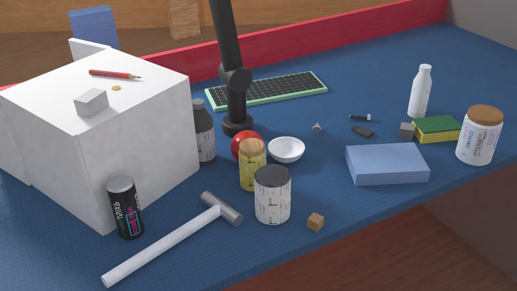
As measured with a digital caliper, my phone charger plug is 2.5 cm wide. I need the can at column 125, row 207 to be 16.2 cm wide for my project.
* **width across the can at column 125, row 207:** 5.1 cm.
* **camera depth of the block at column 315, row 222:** 93 cm.
